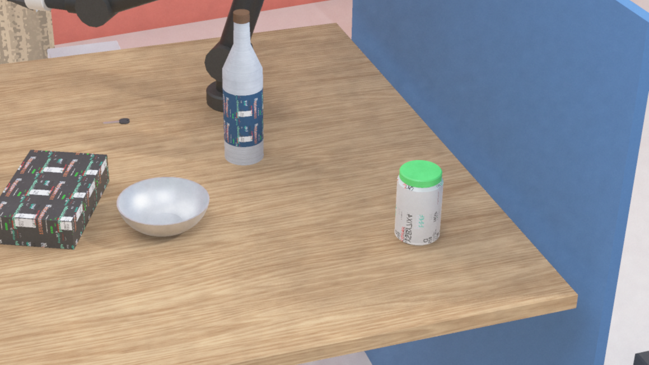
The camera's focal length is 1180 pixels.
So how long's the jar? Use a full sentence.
The span of the jar along its longest direction is 0.15 m.

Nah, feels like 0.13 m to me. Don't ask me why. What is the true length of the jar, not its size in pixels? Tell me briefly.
Along its longest axis, the jar measures 0.15 m.

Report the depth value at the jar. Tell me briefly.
The jar sits 1.98 m from the camera.

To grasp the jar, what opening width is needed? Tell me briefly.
Edge to edge, the jar spans 0.08 m.

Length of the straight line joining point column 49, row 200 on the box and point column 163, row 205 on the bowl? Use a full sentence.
A string stretched from point column 49, row 200 on the box to point column 163, row 205 on the bowl would measure 0.2 m.

